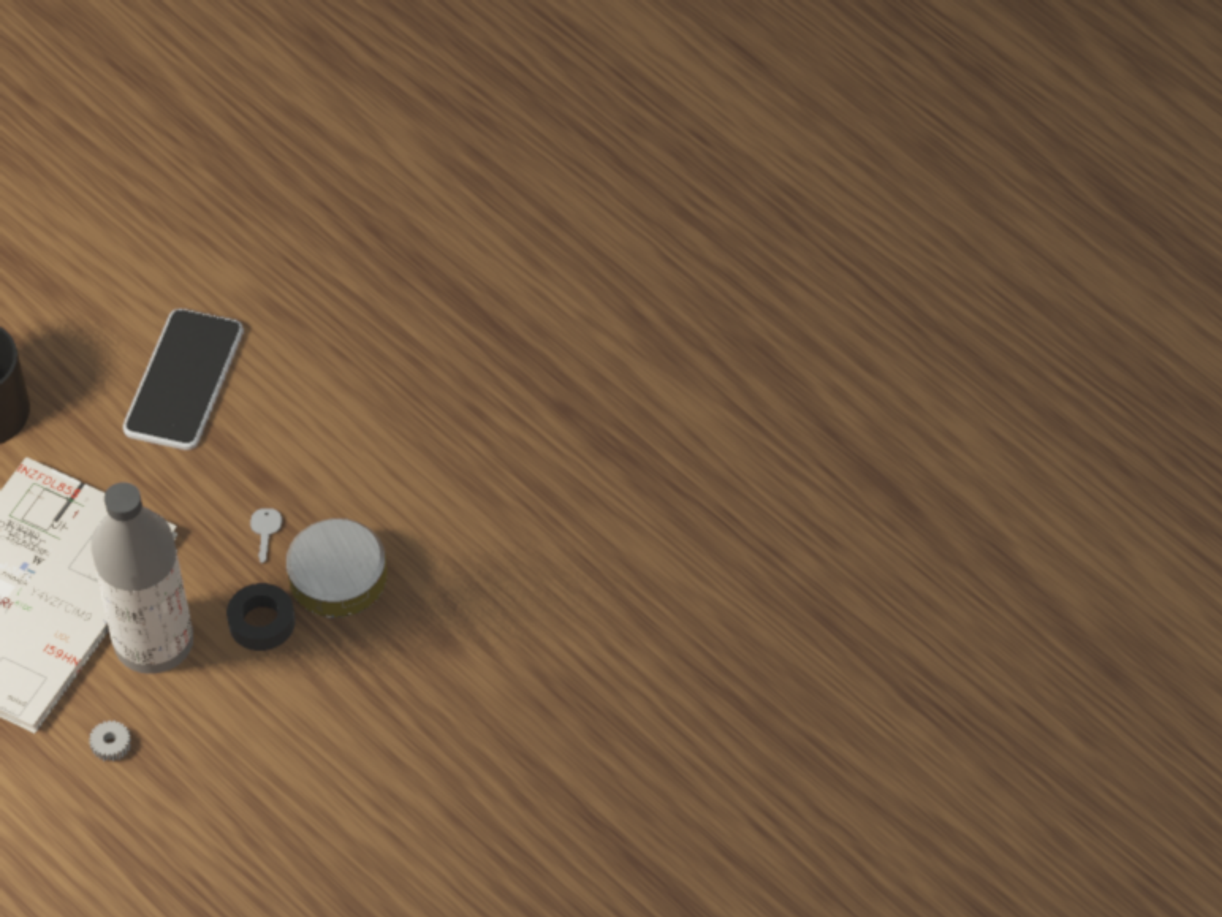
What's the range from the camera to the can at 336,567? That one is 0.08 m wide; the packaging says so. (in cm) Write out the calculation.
True span ~ 8.0 cm (your figure)
Edge pixels: (287, 567), (385, 567)
Span in pixels = 385 - 287 = 98 px
Focal length ~ 4390 px
Distance = focal length * true span / span in pixels = 4390 * 8.0 / 98 = 358.4 cm
